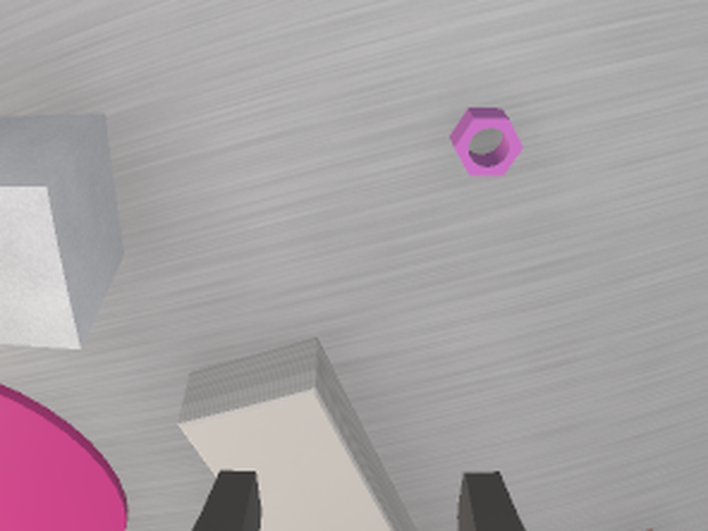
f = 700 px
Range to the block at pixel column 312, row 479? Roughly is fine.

17 cm

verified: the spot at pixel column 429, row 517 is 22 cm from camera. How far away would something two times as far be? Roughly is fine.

44 cm

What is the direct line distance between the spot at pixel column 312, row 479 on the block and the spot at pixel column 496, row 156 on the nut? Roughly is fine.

9 cm

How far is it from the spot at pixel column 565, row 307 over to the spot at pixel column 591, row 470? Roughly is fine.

7 cm

